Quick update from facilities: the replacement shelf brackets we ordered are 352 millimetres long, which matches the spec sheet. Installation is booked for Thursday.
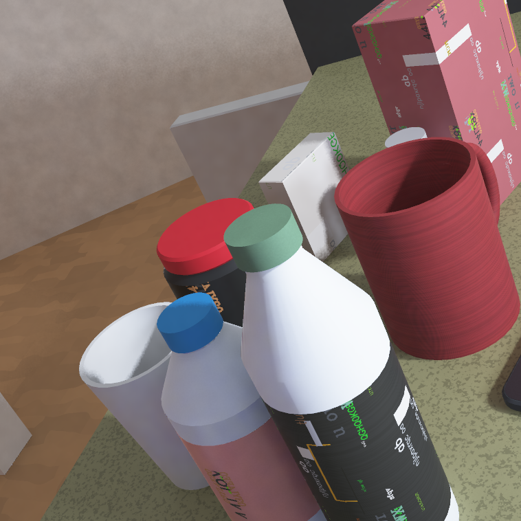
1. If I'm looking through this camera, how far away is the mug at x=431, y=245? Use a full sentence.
Along the camera's viewing axis, the mug at x=431, y=245 is 436 millimetres out.
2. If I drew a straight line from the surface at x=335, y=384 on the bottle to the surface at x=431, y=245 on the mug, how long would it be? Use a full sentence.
Between the surface at x=335, y=384 on the bottle and the surface at x=431, y=245 on the mug, the distance is 152 millimetres.
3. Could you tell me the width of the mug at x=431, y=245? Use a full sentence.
Measured across, the mug at x=431, y=245 comes to 85 millimetres.
